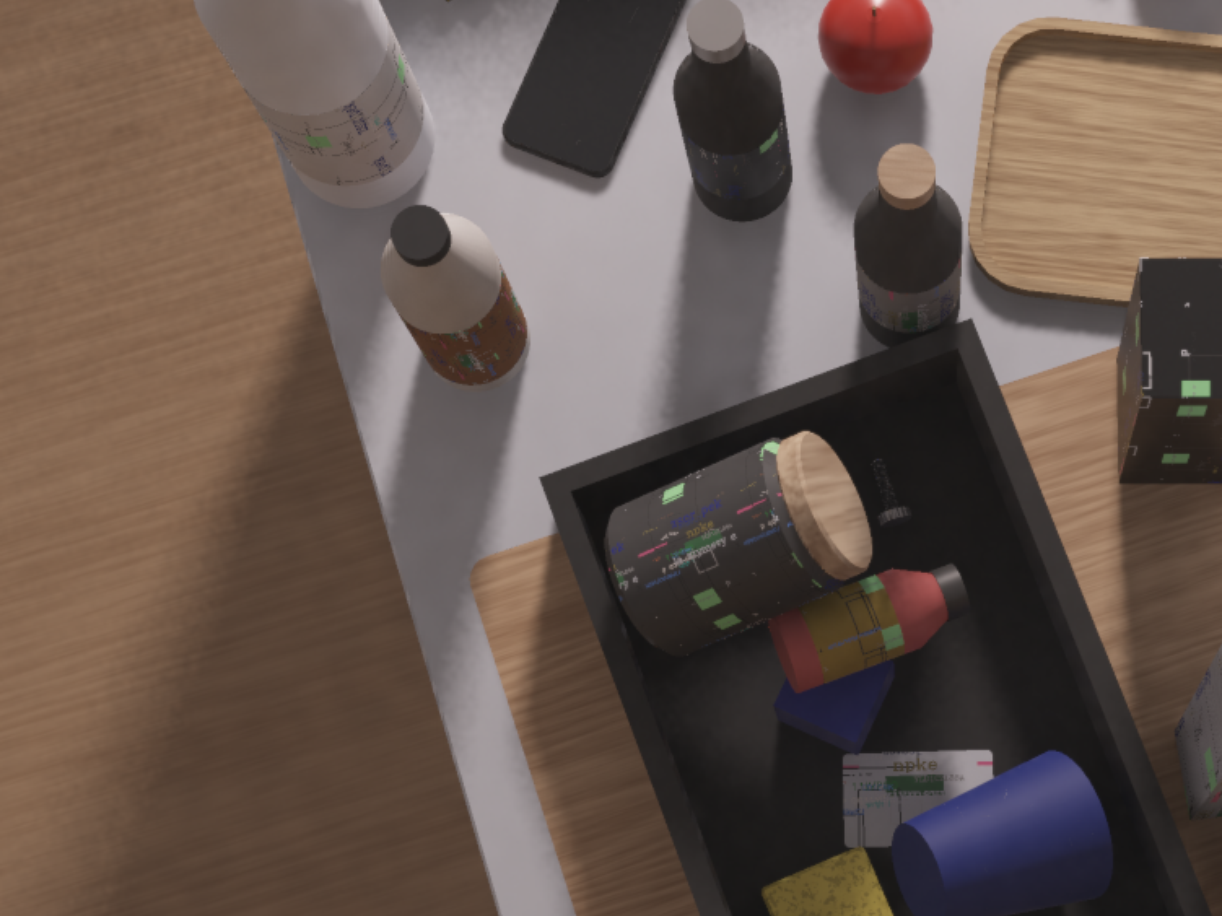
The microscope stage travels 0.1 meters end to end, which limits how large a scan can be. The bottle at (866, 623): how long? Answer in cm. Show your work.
Depth ≈ 159.5 cm
Edges: (778, 655), (964, 586)
Span in pixels = √((964 - 778)² + (655 - 586)²) = 198 px
Focal length ≈ 2910 px
Physical span = depth × span in pixels / focal length = 159.5 × 198 / 2910 = 10.9 cm
